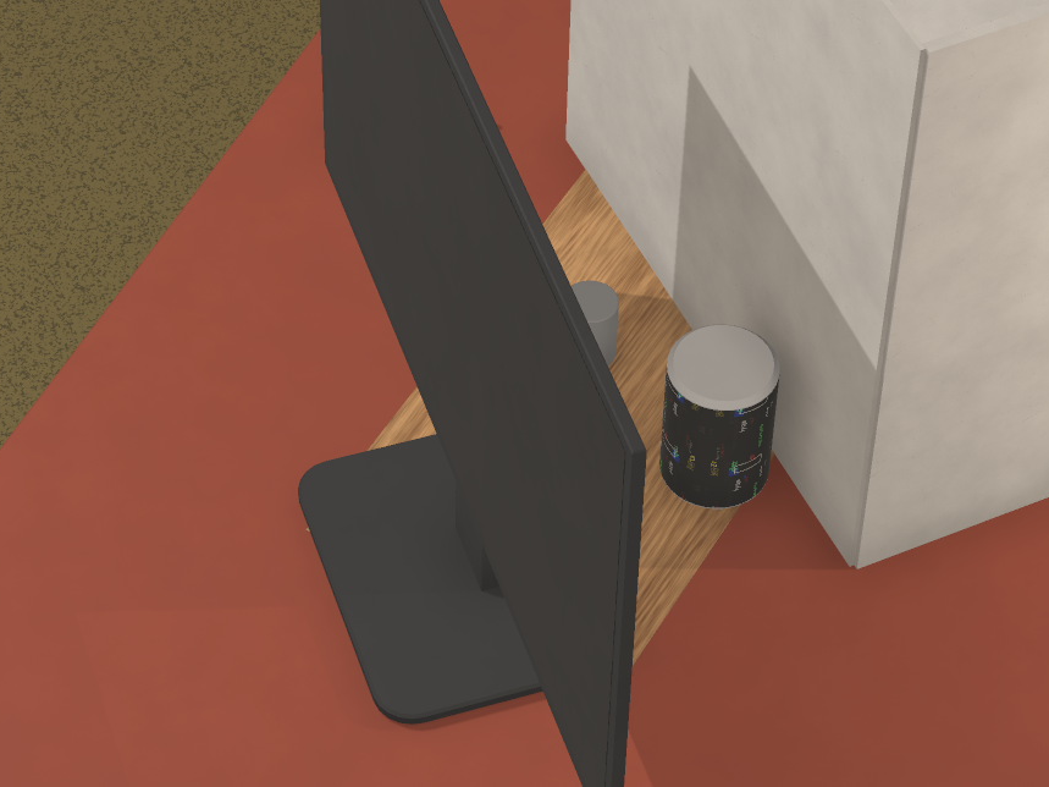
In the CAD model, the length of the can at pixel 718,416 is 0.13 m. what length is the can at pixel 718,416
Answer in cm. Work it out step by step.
True size = 13.0 cm (your figure)
Answer: 13.0 cm
